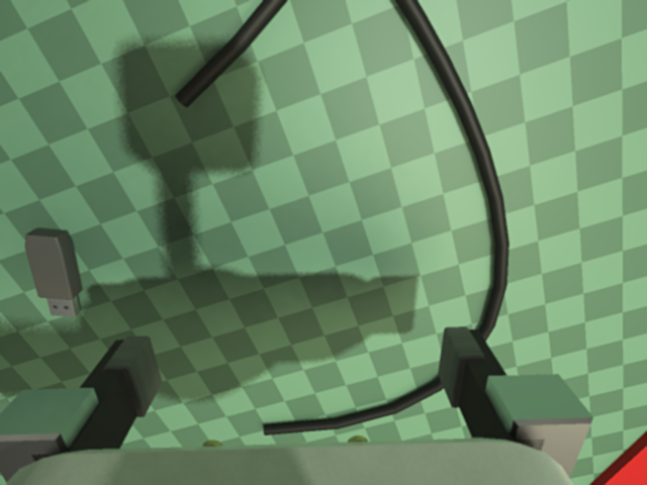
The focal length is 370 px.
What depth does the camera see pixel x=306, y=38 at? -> 5.5 inches
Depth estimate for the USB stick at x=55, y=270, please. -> 6.7 inches
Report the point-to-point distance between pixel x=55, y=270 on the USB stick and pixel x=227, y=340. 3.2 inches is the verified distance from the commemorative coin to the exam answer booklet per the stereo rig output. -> 3.5 inches
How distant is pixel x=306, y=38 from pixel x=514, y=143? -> 3.8 inches
